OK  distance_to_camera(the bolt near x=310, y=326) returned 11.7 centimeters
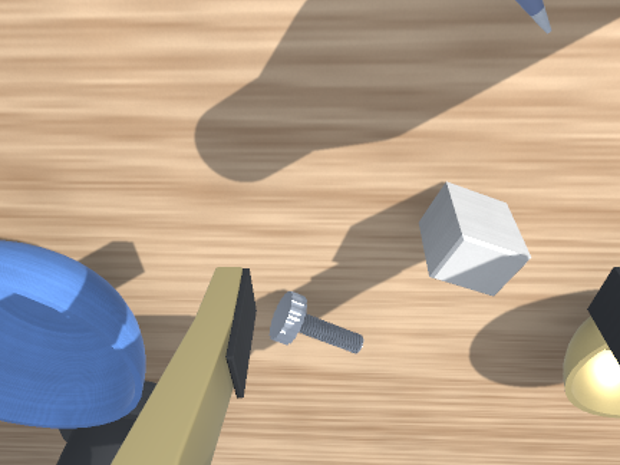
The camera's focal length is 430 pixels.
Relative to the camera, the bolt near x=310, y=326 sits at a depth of 11.7 centimeters.
